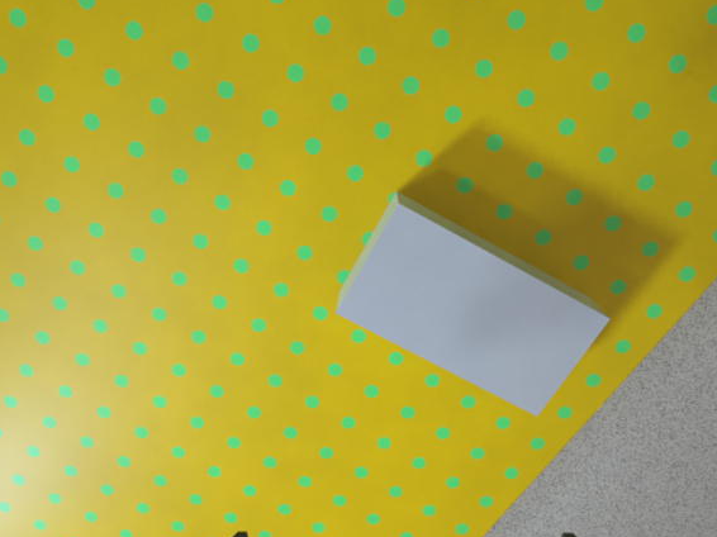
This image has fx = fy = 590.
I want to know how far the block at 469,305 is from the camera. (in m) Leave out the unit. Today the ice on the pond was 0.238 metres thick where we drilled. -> 0.217
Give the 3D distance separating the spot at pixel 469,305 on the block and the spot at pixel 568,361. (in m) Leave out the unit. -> 0.045
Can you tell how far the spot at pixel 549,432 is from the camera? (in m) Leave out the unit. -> 0.259
